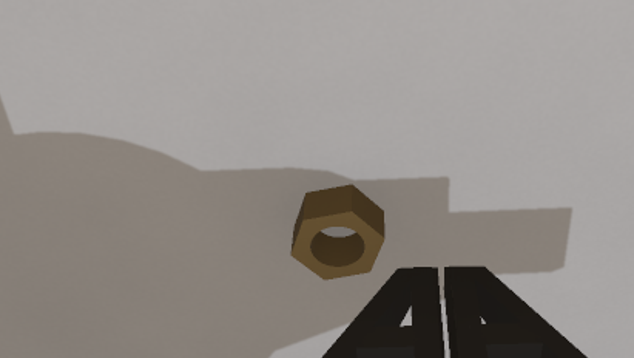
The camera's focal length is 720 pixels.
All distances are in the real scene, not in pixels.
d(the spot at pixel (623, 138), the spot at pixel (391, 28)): 4cm
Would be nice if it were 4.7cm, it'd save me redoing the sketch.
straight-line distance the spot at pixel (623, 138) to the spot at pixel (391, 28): 4cm
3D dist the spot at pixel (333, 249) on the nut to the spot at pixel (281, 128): 2.3cm
